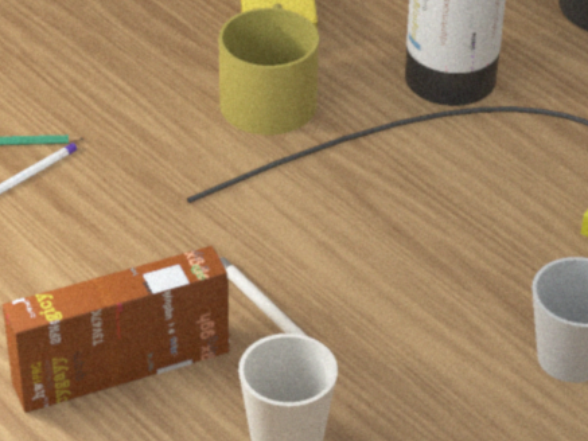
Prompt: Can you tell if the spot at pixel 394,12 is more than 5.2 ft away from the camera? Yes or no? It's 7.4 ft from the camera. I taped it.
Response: yes

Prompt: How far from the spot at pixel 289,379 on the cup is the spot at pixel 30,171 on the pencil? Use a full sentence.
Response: The vector from the spot at pixel 30,171 on the pencil to the spot at pixel 289,379 on the cup has a length of 1.4 ft.

